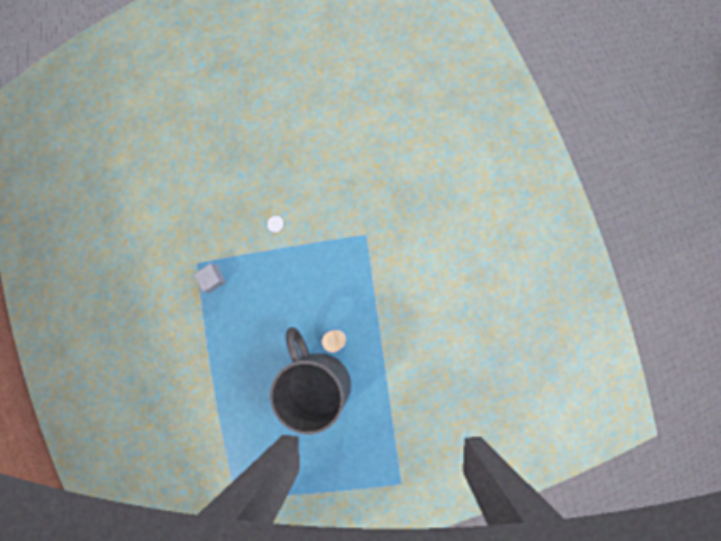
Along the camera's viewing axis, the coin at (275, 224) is 55.8 centimetres out.
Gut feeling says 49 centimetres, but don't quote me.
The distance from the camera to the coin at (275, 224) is 55.8 centimetres.
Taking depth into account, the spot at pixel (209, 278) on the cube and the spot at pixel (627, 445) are 58.2 centimetres apart.
